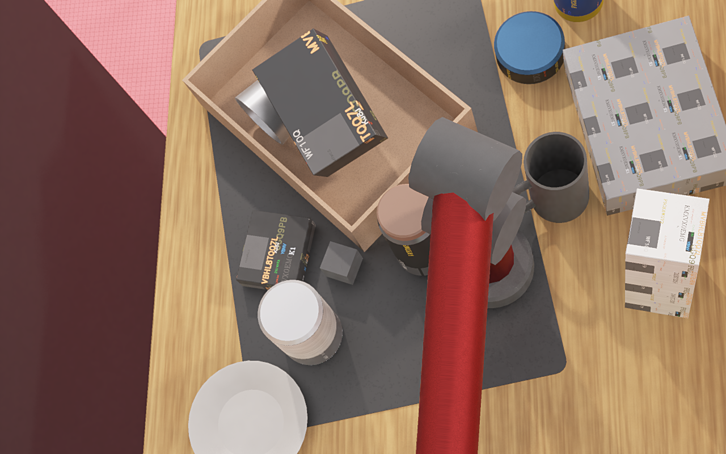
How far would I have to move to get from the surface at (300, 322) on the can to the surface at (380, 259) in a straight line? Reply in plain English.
16.5 cm or so.
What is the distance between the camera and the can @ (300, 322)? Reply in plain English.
It's roughly 133.4 cm from the lens.
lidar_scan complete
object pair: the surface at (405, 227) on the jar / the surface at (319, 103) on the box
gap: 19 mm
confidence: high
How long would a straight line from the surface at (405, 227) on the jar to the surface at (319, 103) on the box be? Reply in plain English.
Roughly 19.4 cm. The 19 mm figure must have the wrong number or unit.
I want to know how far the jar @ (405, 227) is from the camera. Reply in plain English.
I'd say 130.9 cm.
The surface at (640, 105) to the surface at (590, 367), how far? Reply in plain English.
They're about 30.3 cm apart.
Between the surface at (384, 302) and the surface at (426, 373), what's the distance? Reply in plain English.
Around 31.2 cm, point to point.
